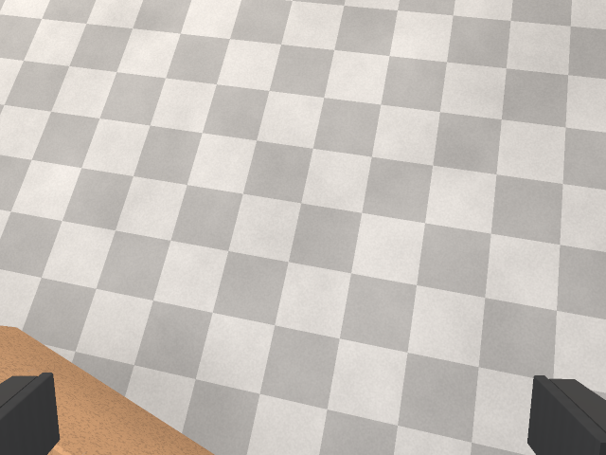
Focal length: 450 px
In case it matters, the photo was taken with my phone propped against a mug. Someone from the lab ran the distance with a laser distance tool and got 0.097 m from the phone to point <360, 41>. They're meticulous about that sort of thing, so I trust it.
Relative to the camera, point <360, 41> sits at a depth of 0.097 m.
